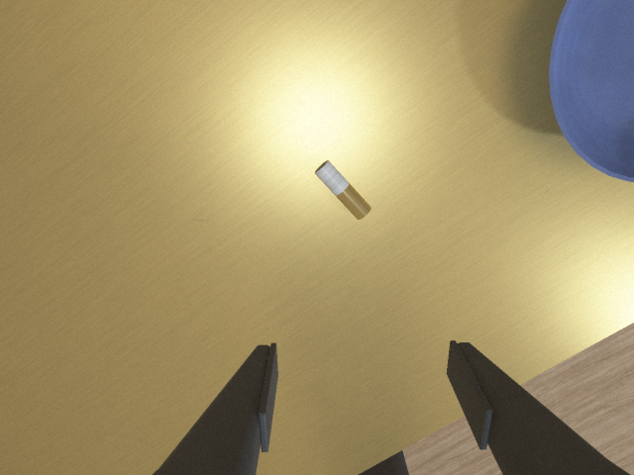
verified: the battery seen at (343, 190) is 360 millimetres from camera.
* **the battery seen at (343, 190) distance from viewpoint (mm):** 360
